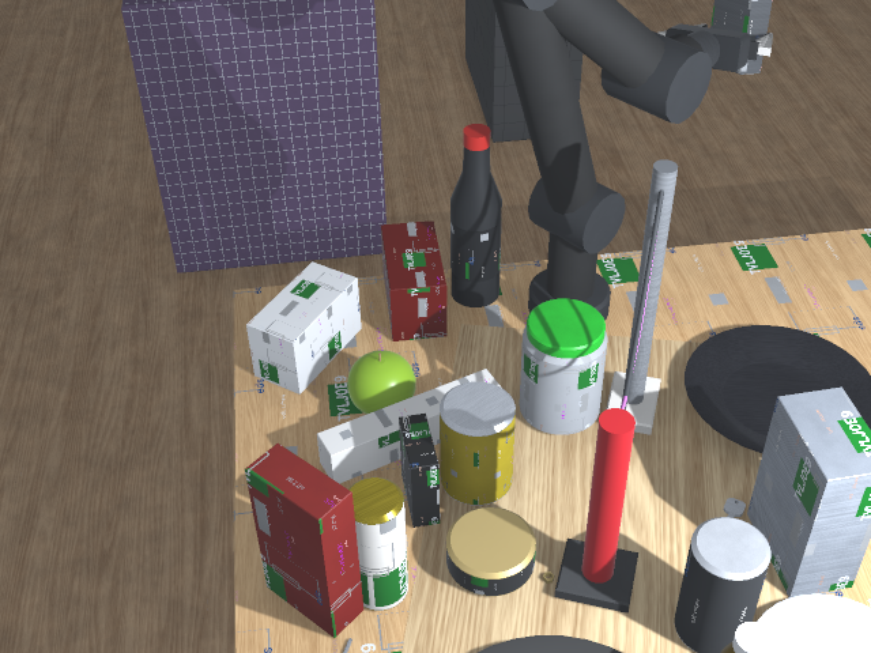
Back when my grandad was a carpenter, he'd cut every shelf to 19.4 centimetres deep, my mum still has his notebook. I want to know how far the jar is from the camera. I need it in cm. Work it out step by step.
Actual size ≈ 8.5 cm
Opposite edges: (521, 362), (603, 371)
Apparent size = √((603 - 521)² + (371 - 362)²) = 82 px
Focal length ≈ 1130 px
Depth = focal length · actual size / apparent size = 1130 · 8.5 / 82 = 117.1 cm
